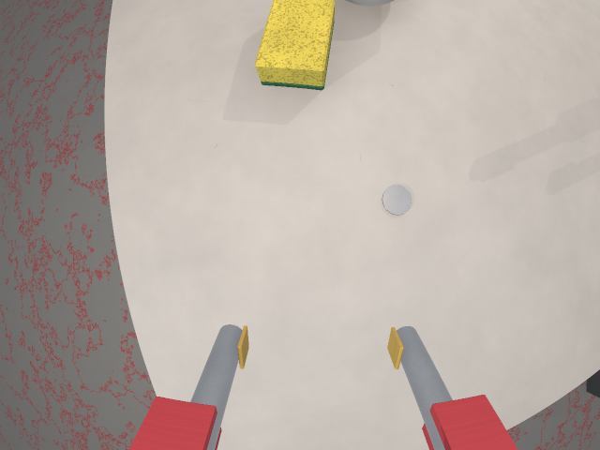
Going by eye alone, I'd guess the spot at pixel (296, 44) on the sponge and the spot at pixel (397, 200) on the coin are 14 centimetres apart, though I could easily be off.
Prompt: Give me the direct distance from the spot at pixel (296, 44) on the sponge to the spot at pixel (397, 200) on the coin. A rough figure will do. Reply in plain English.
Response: As the crow flies, the spot at pixel (296, 44) on the sponge to the spot at pixel (397, 200) on the coin is 16 centimetres.

